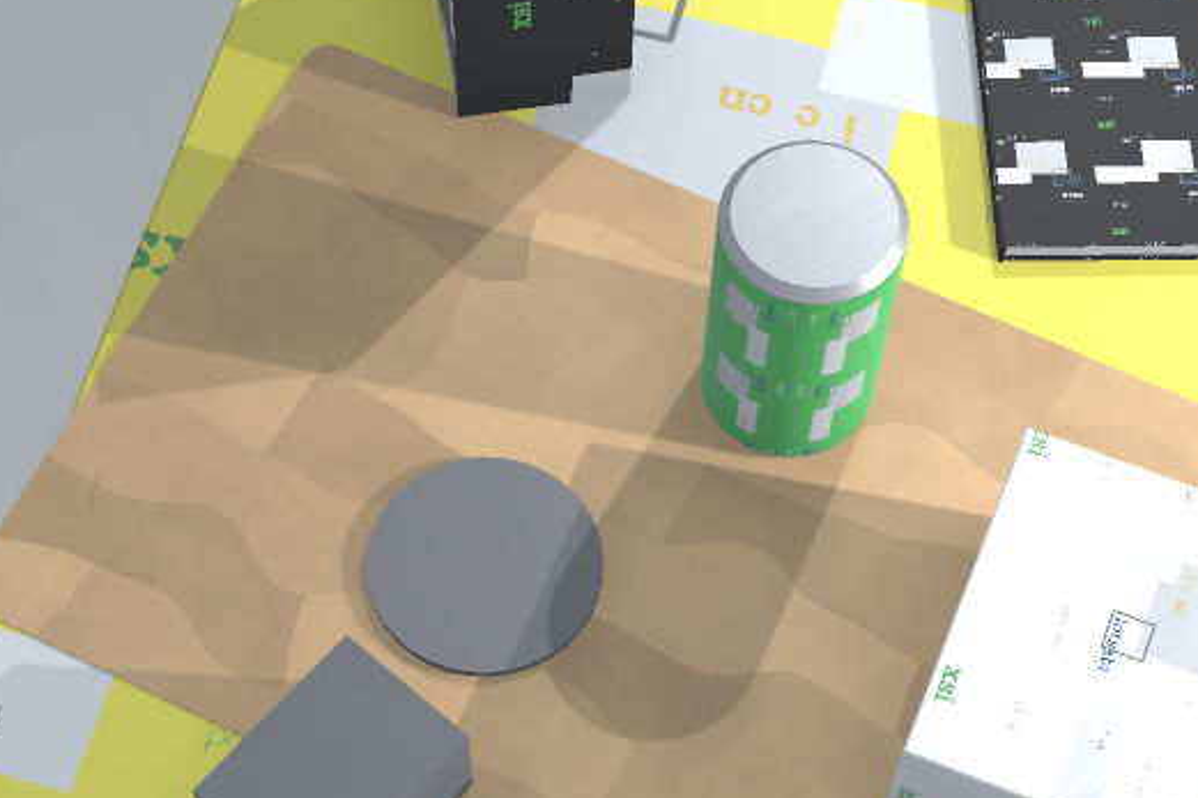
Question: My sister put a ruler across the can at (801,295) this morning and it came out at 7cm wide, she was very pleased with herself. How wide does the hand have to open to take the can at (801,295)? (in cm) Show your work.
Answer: Real size ≈ 7.0 cm (as stated)
Answer: 7.0 cm
